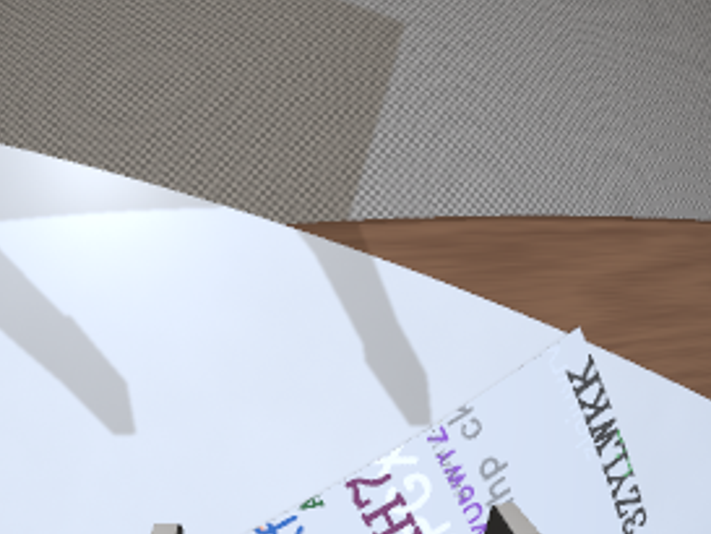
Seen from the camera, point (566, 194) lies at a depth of 113.9 cm.
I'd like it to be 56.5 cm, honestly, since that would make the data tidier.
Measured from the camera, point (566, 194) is 113.9 cm away.
